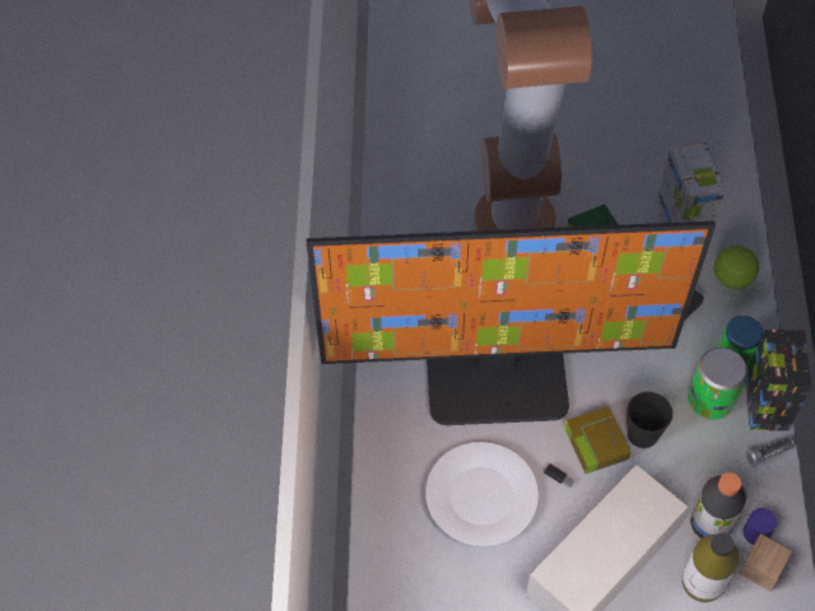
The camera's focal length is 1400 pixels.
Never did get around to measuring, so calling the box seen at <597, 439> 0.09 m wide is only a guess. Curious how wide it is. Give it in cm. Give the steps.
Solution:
Depth ≈ 215.6 cm
Opposite edges: (574, 450), (619, 429)
Size in pixels = √((619 - 574)² + (450 - 429)²) = 50 px
Real size = depth · size in pixels / focal length = 215.6 · 50 / 1400 = 7.7 cm
